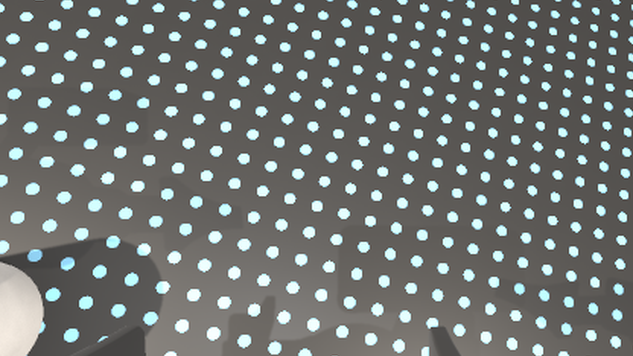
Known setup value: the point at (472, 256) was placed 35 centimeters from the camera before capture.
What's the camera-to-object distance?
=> That's given as 35 centimeters.
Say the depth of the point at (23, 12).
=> It's 42.1 centimeters away.
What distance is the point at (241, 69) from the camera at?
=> The depth is 40.8 centimeters.
